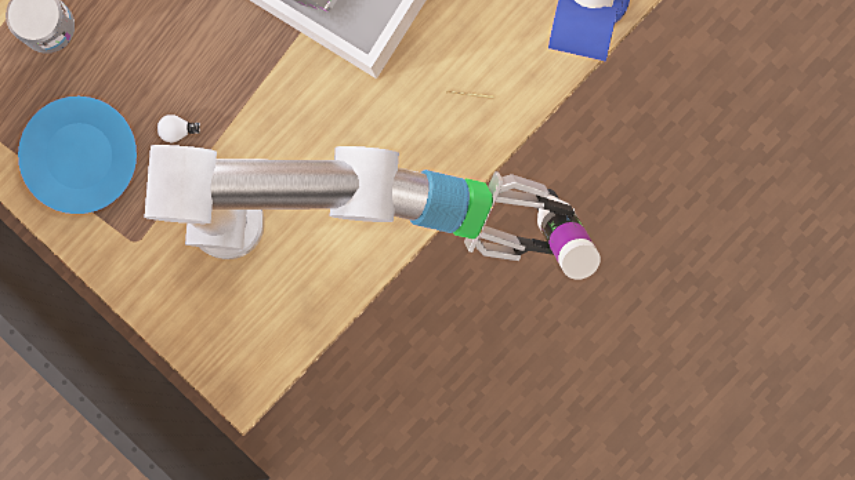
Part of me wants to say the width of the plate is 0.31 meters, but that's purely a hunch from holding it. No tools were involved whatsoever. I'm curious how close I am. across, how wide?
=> 0.16 meters
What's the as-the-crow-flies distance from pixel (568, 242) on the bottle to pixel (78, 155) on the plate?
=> 0.79 meters
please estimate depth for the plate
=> 4.01 meters
